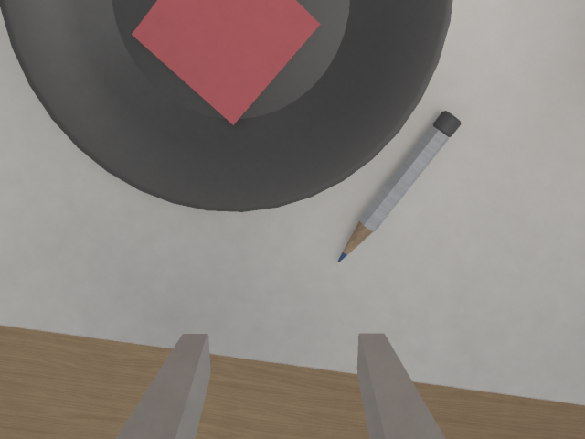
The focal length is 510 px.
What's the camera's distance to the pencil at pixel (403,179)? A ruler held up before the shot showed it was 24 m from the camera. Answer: That 24 m doesn't fit this picture. I'd estimate 23.8 cm.
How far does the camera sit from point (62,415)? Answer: Approximately 138.6 cm.
